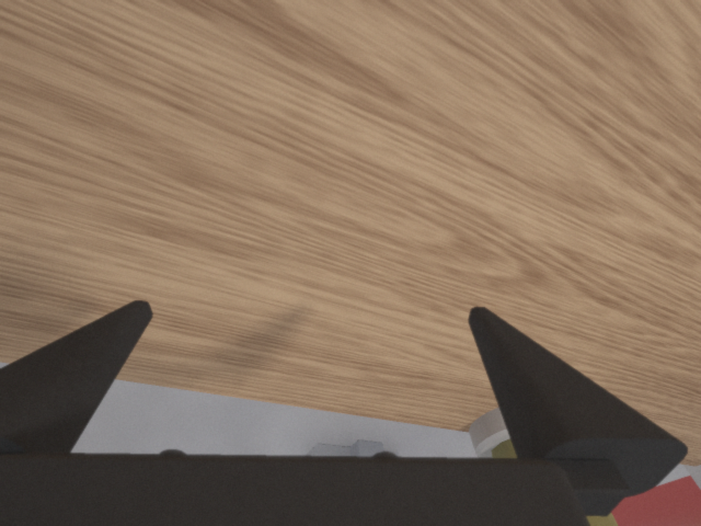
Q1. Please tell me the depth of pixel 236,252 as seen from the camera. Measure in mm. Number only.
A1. 155

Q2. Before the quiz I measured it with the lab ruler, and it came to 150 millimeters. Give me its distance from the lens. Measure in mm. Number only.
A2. 150

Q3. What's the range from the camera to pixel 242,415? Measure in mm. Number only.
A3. 1644

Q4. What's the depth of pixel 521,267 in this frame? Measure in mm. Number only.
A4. 170

